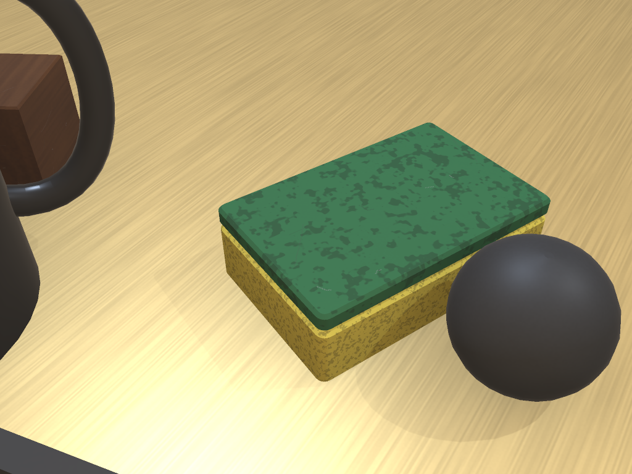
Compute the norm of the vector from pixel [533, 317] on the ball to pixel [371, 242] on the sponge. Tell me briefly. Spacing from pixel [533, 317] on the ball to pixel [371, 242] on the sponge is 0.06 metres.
0.06 metres, going by the figure you gave.
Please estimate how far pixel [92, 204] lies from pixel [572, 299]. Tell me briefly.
I get 0.203 metres.
